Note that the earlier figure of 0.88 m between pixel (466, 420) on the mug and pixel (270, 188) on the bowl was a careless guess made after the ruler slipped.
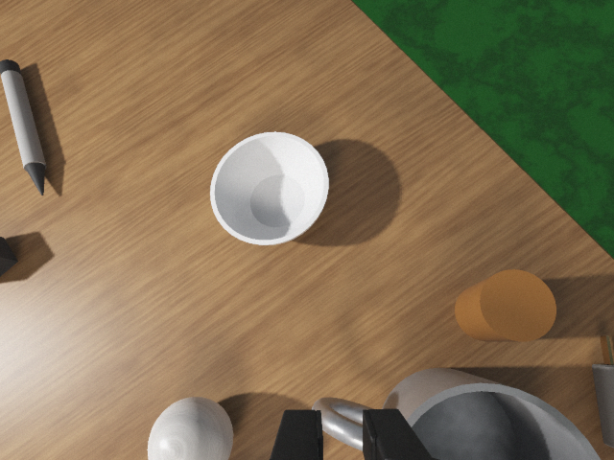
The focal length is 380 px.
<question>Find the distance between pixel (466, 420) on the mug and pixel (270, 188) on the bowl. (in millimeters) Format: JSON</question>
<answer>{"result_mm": 195}</answer>
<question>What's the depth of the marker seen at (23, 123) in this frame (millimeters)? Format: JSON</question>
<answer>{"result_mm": 320}</answer>
